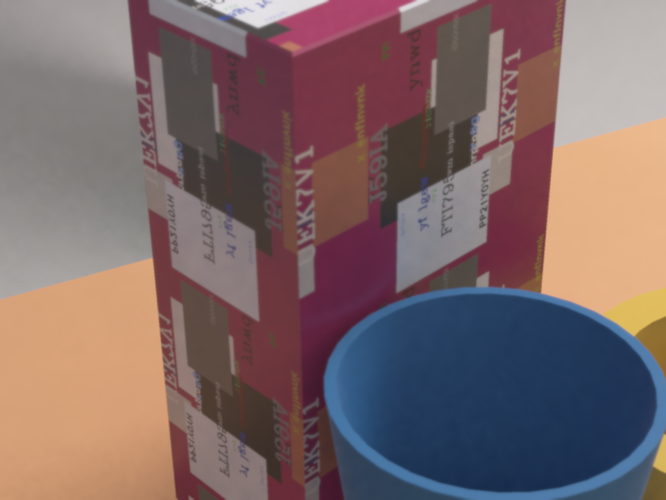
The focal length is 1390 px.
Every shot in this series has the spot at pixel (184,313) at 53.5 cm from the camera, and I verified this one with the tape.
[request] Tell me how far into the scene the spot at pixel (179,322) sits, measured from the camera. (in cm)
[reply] In camera coordinates, the spot at pixel (179,322) has a depth of 54.1 centimeters.
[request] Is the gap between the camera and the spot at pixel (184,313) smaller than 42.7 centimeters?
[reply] No
